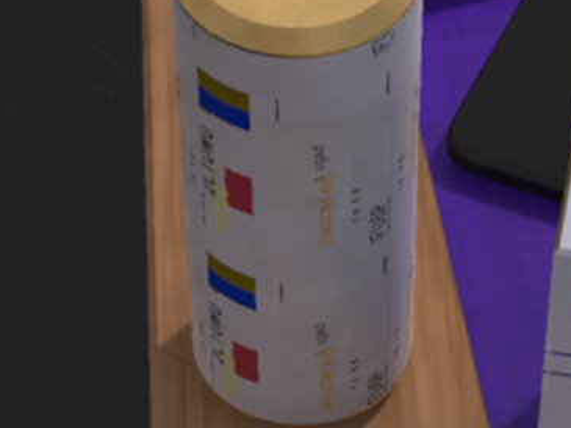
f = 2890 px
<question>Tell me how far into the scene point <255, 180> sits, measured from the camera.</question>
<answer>The depth is 24.5 in.</answer>
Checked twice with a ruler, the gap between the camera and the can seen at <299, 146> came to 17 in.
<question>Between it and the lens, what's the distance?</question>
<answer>17 in from the camera.</answer>
